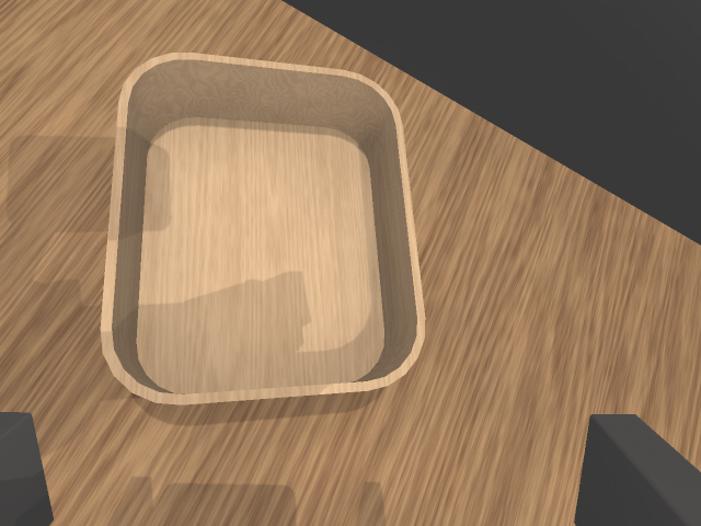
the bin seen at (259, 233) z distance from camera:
25.9 cm
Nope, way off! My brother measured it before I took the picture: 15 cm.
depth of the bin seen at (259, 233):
15 cm
